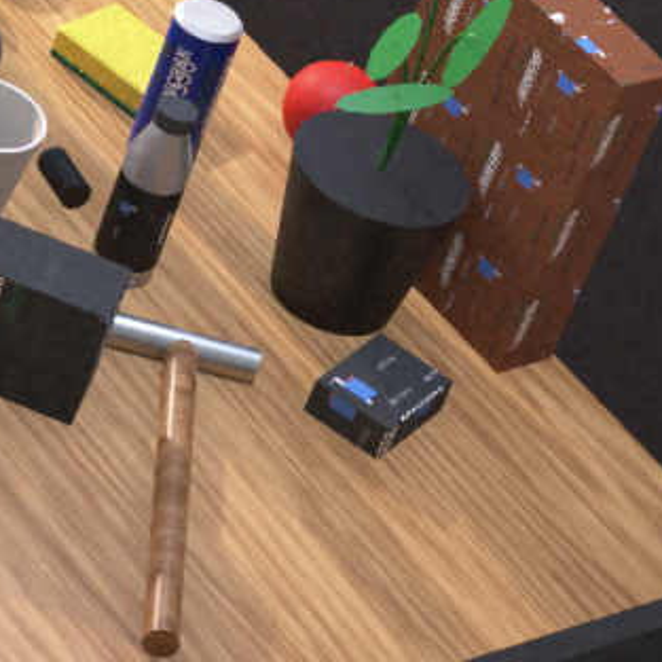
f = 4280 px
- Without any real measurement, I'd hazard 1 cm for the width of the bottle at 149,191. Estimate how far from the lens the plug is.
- 314 cm
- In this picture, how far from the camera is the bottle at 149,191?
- 304 cm
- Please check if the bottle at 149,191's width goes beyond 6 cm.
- No
